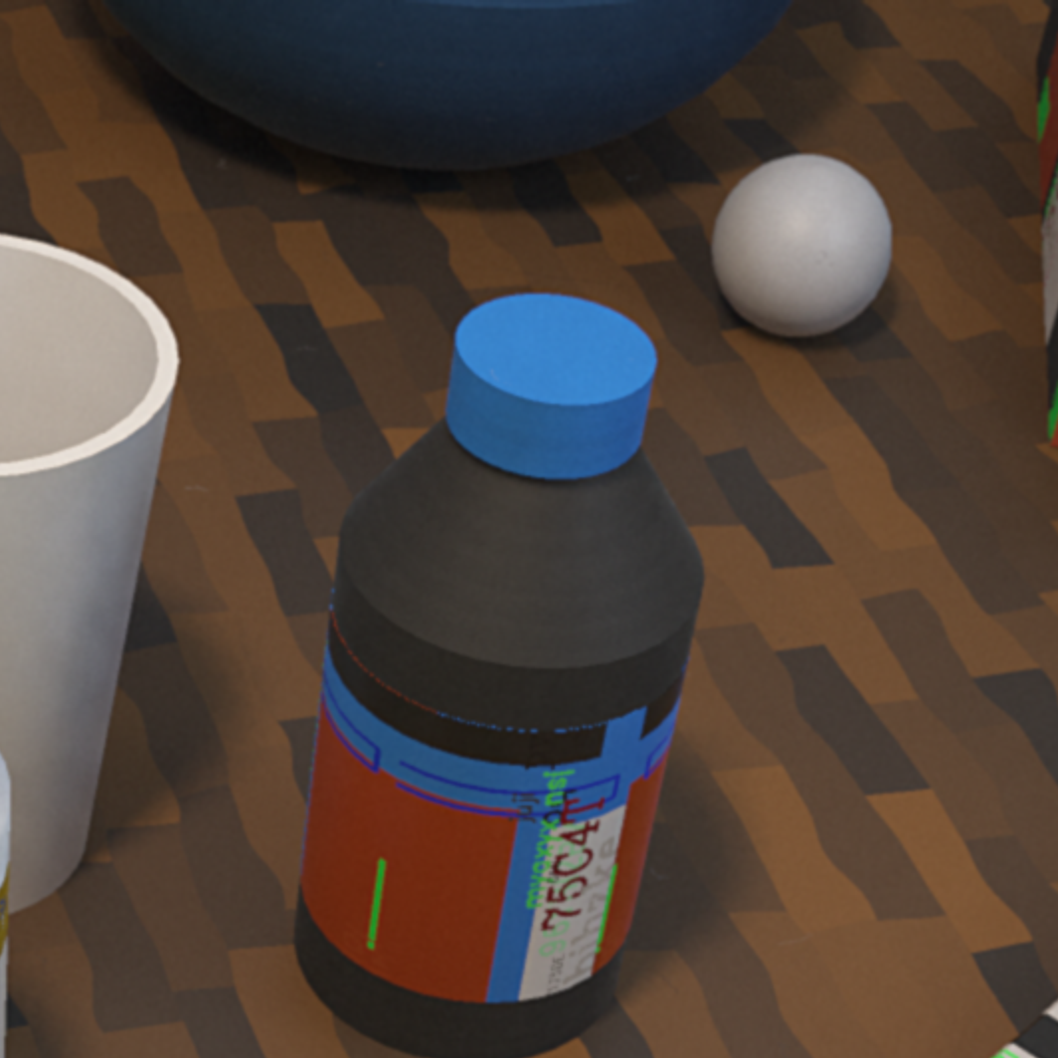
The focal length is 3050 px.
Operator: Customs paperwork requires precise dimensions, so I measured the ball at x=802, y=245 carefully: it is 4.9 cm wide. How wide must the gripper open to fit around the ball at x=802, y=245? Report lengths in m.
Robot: 0.049 metres
